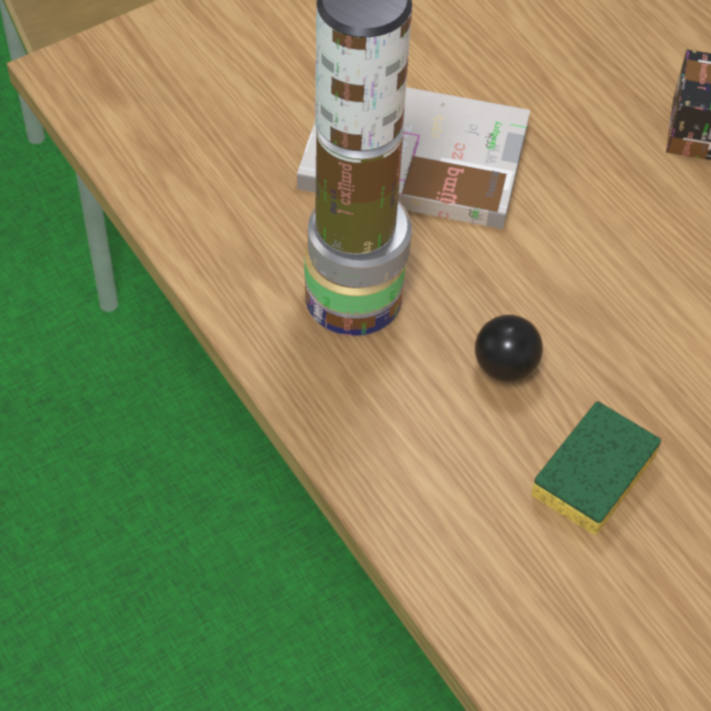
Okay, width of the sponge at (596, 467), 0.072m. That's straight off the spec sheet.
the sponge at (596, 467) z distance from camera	1.359m.
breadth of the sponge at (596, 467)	0.072m.
